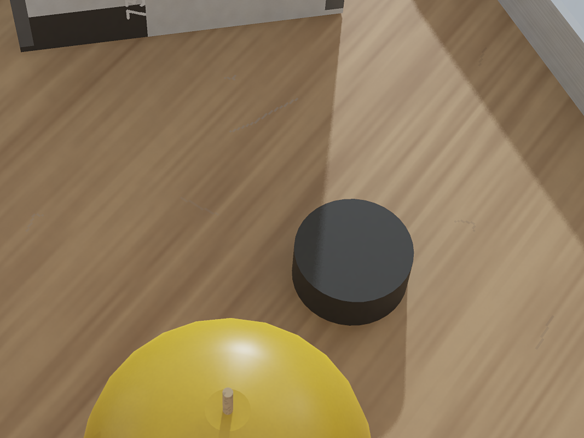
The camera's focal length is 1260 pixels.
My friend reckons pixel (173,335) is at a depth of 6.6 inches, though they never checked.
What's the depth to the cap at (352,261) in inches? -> approx. 15.4 inches
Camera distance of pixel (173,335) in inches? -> approx. 12.8 inches
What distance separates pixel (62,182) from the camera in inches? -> approx. 16.5 inches
